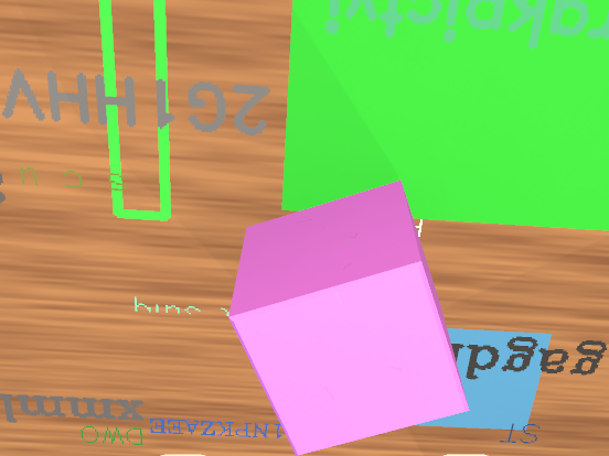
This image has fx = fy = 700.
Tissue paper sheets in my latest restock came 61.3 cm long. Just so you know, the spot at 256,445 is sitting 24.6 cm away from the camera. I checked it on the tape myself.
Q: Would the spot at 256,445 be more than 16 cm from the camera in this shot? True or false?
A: true
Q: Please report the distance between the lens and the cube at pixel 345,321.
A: 16.4 cm from the camera.
